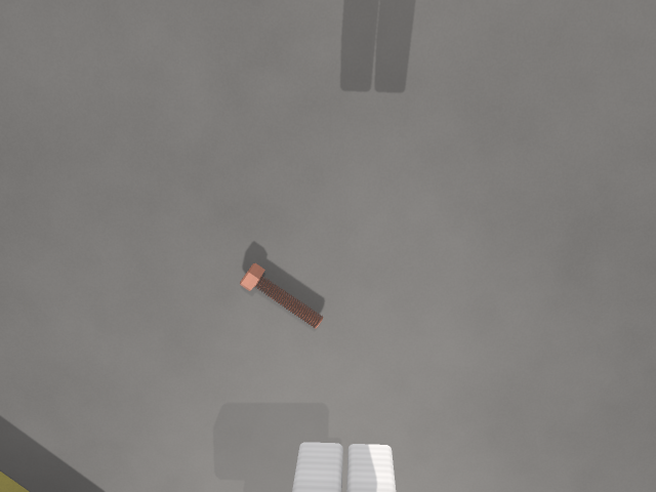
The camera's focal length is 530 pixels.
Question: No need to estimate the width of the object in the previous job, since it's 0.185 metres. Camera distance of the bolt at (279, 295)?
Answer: approximately 0.202 metres

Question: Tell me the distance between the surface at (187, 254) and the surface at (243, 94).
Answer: approximately 0.064 metres

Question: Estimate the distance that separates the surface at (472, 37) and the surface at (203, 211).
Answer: approximately 0.114 metres

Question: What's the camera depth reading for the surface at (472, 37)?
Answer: approximately 0.179 metres

